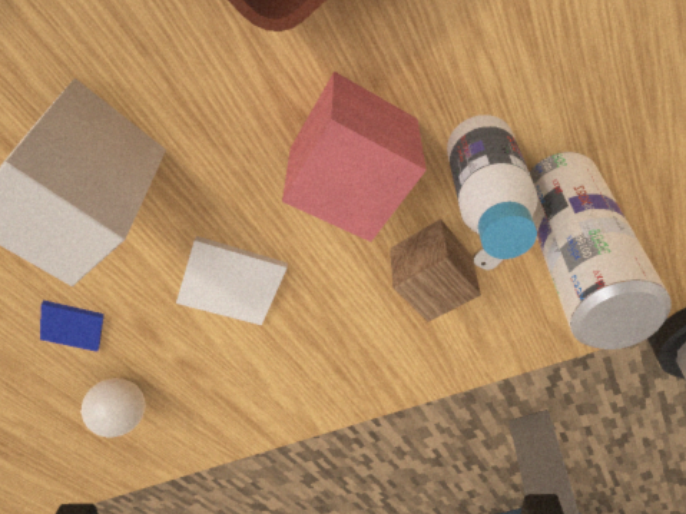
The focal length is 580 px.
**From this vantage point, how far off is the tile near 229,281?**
Roughly 45.7 cm.

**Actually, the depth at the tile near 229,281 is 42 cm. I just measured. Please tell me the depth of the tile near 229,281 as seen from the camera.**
42 cm.

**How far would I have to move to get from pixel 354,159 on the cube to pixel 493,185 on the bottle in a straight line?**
Roughly 7.1 cm.

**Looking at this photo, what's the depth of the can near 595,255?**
Roughly 27.8 cm.

